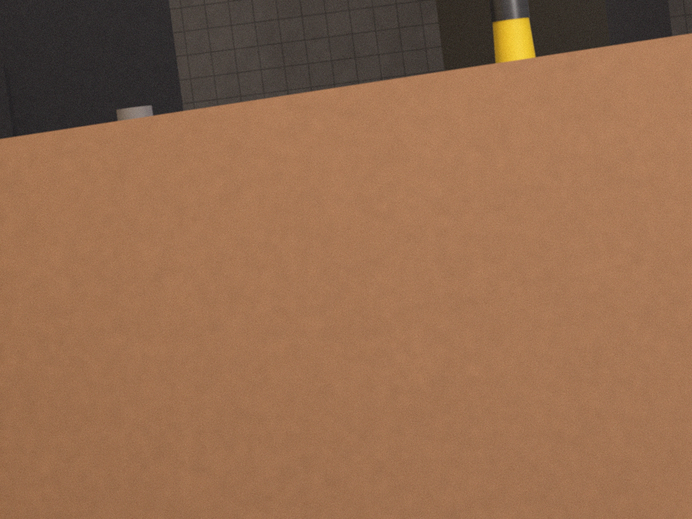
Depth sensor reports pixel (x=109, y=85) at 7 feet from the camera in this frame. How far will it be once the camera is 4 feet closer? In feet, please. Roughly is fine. 3 feet
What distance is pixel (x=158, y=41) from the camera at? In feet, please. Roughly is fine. 7 feet
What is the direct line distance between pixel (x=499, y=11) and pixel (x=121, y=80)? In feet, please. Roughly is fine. 2 feet
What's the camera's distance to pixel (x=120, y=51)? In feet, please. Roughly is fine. 7 feet
